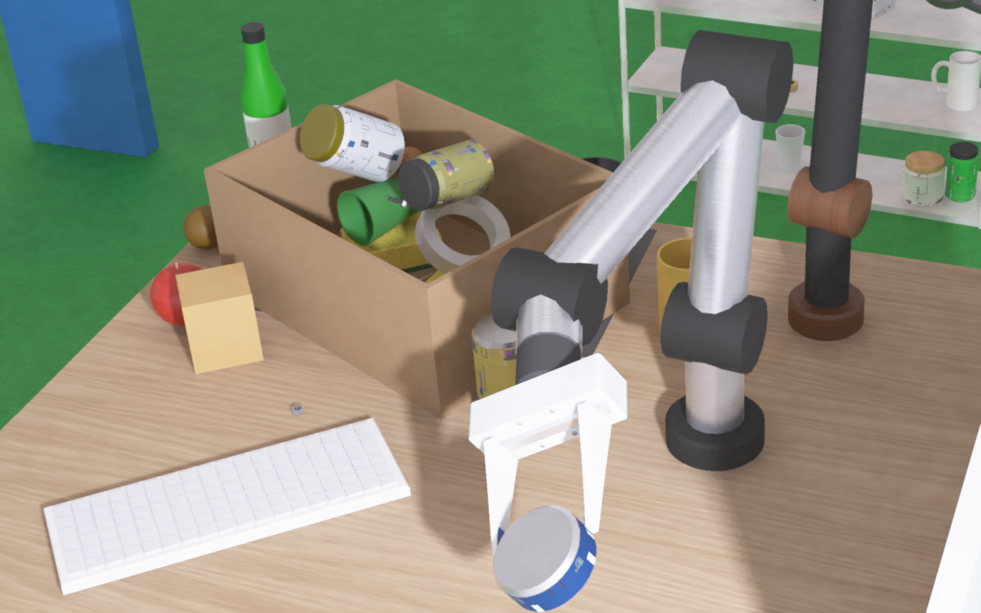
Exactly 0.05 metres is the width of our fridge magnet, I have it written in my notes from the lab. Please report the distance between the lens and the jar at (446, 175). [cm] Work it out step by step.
Actual size ≈ 6.3 cm
Opposite edges: (437, 149), (454, 201)
Size in pixels = √((454 − 437)² + (201 − 149)²) = 55 px
Focal length ≈ 1750 px
Distance = focal length × actual size / size in pixels = 1750 × 6.3 / 55 = 200.5 cm
